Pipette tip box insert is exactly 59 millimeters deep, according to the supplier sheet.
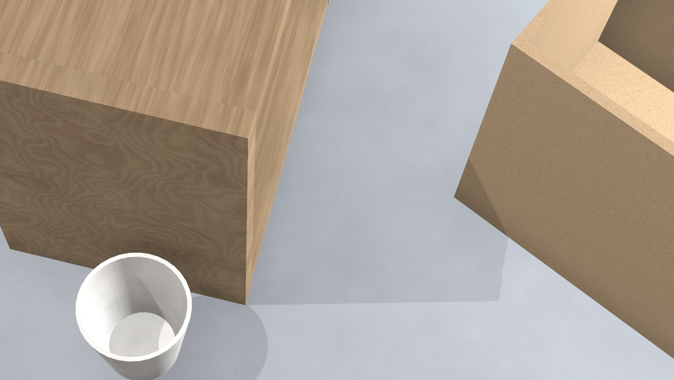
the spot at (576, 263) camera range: 890 millimeters.
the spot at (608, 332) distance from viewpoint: 904 millimeters.
